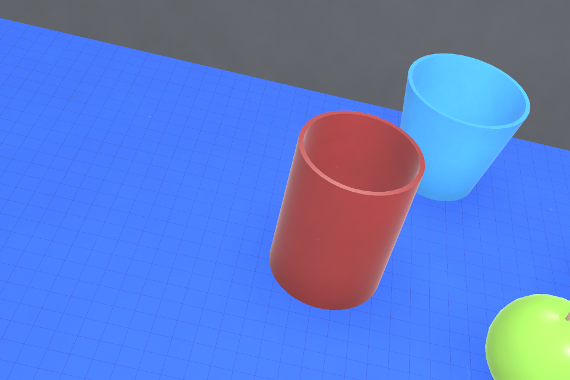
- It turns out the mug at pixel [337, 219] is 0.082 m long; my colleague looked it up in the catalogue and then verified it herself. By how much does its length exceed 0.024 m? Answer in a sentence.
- That would be 0.058 m.
